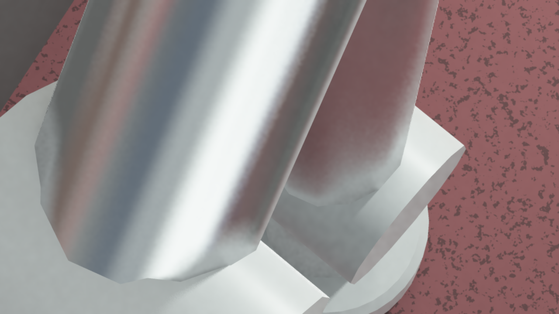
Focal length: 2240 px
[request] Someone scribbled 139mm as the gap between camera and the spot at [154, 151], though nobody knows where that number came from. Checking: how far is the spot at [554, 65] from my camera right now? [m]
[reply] 1.047 m
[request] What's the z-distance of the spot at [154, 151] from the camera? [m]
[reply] 0.457 m
